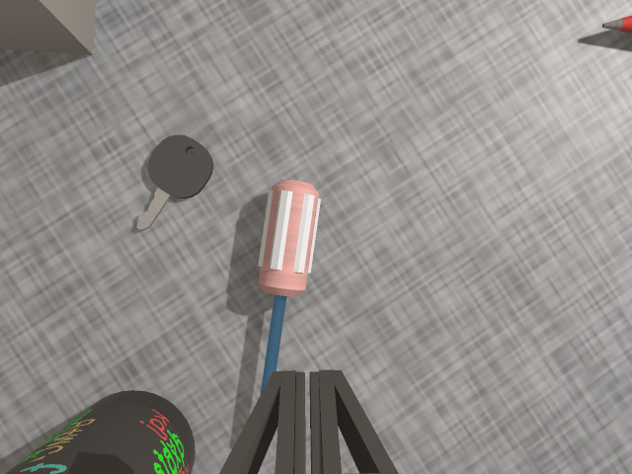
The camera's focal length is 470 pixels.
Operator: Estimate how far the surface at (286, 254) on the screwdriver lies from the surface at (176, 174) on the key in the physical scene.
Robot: Straight line: 5.9 centimeters.
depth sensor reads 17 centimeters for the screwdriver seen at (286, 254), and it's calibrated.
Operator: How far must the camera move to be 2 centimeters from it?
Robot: That would be 15 centimeters.
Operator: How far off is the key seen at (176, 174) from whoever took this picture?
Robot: 18.4 centimeters.
